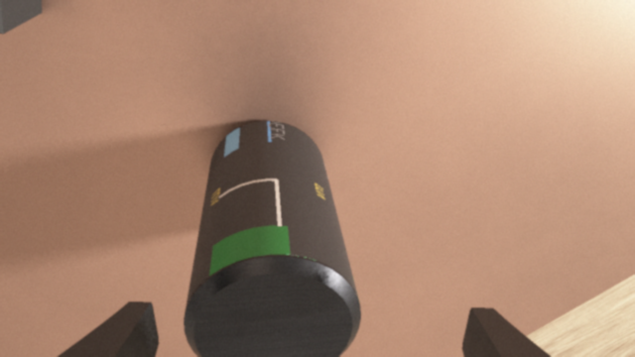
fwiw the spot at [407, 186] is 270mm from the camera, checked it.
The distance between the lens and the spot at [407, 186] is 270mm.
